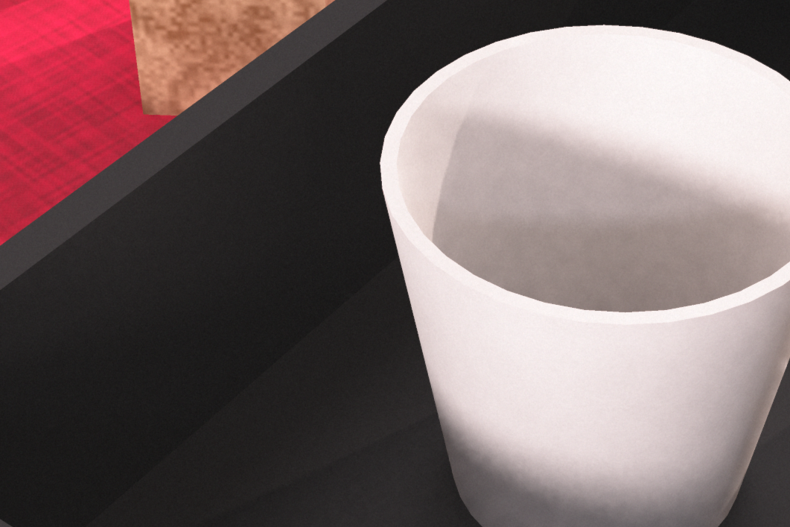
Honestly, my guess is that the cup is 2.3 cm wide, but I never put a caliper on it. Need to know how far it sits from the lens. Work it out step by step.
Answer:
Physical size ≈ 8.0 cm
Edge pixels: (388, 210), (787, 363)
Apparent size = √((787 - 388)² + (363 - 210)²) = 427 px
Focal length ≈ 2190 px
Distance from the camera = focal length · physical size / apparent size = 2190 · 8.0 / 427 = 41.0 cm
